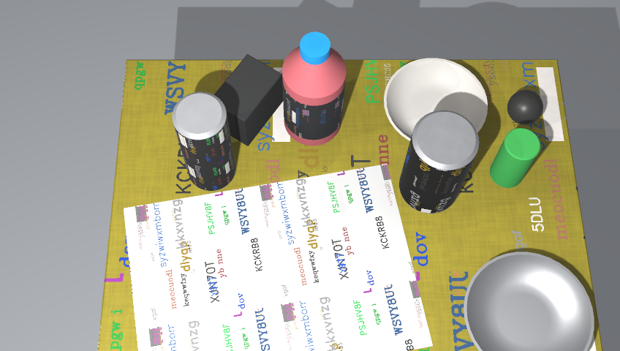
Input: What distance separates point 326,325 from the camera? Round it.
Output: ~84 centimeters
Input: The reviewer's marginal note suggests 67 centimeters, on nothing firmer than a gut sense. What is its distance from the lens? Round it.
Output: ~84 centimeters
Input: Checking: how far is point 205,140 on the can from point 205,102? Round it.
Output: ~4 centimeters
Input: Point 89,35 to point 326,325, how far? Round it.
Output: ~124 centimeters
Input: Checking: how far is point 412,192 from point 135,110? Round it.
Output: ~33 centimeters
